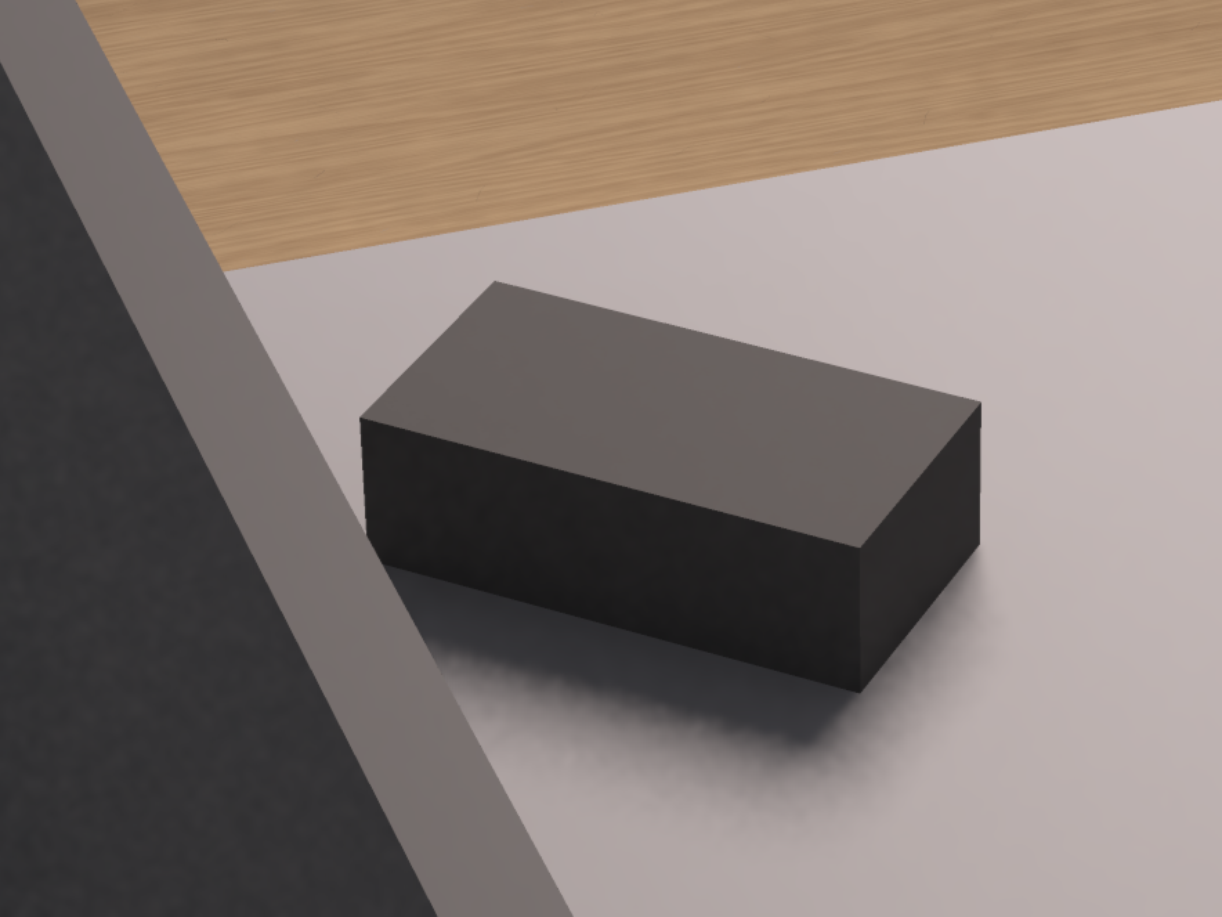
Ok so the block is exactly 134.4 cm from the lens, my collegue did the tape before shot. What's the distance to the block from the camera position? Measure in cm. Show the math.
Depth = 134.4 cm (from the question)
Answer: 134.4 cm
